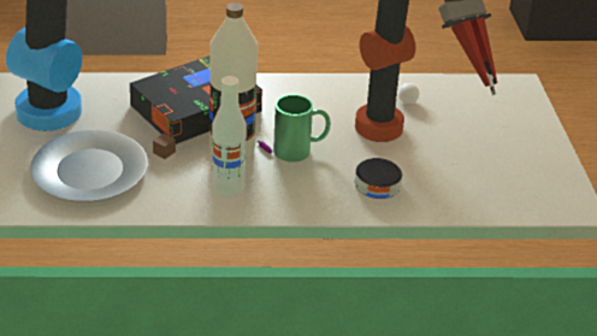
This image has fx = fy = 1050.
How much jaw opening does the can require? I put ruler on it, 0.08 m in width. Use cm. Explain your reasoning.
Actual span ≈ 8.0 cm (from the question)
Answer: 8.0 cm
